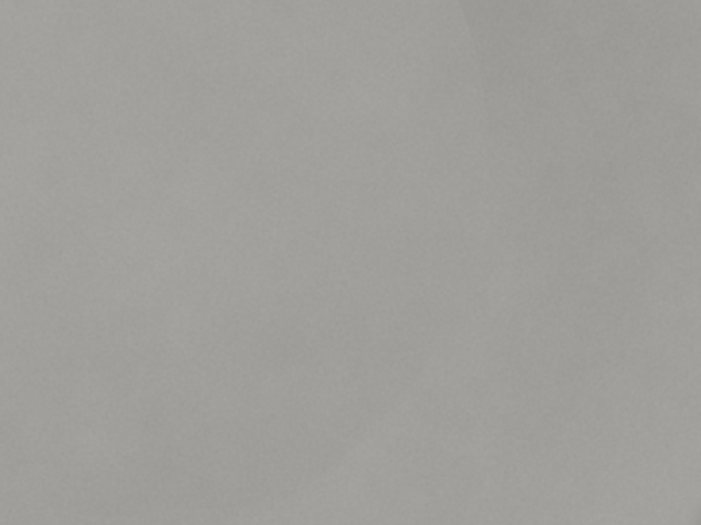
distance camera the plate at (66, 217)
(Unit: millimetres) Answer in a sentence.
The depth is 491 mm.

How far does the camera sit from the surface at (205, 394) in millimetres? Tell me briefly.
Roughly 488 mm from the viewpoint.

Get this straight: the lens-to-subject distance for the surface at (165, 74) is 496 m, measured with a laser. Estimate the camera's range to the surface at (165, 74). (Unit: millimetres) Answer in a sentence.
I think there's been a mix-up: it looks like 496 mm, not 496 m.

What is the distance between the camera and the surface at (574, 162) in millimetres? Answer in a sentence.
The camera is 491 mm from the surface at (574, 162).

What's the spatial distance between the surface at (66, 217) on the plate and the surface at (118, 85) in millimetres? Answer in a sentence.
I get 25 mm.

